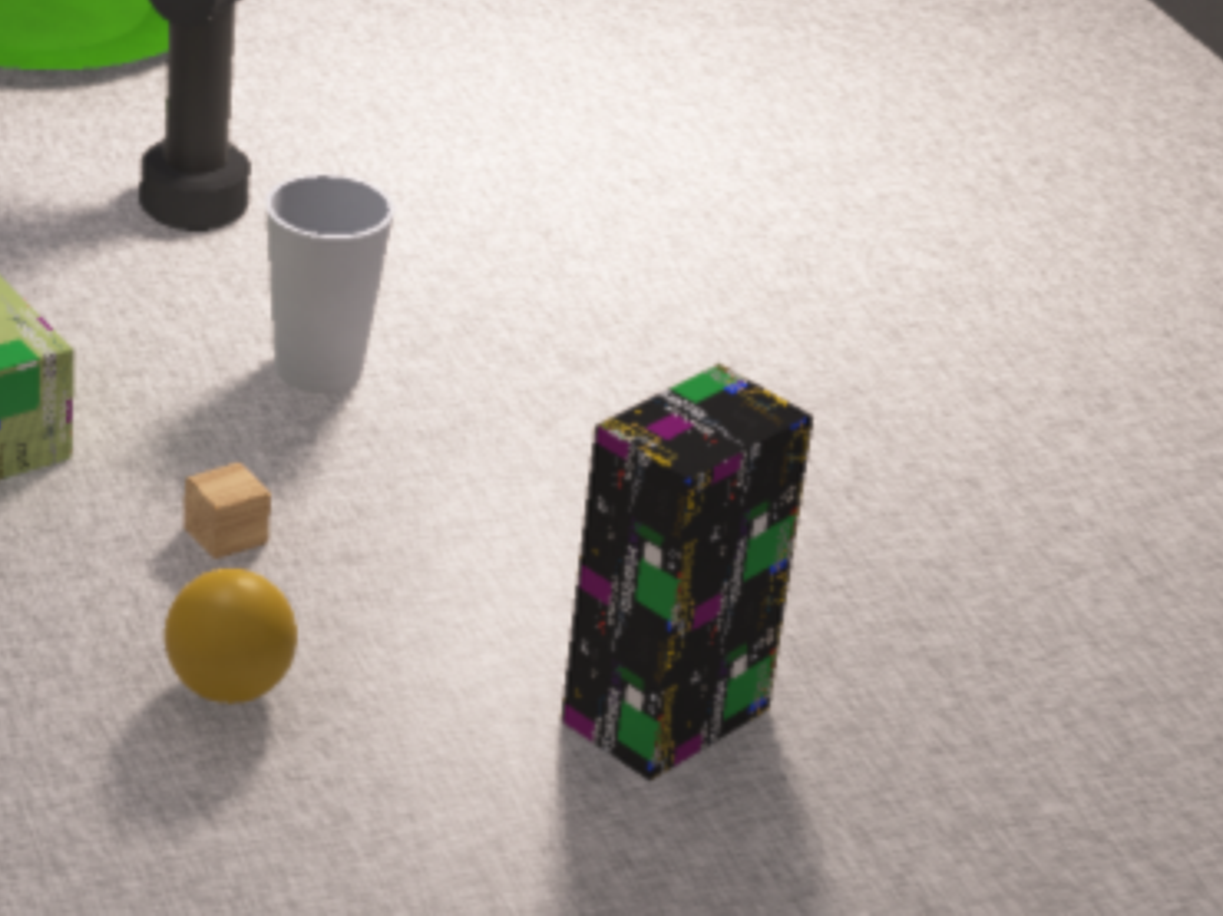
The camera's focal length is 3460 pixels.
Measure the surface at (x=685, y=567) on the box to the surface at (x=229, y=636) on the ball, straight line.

Approx. 0.23 m

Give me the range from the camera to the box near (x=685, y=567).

Approx. 1.63 m

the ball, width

Approx. 0.06 m

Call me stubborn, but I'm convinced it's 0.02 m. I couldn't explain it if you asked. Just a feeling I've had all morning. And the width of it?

Approx. 0.06 m

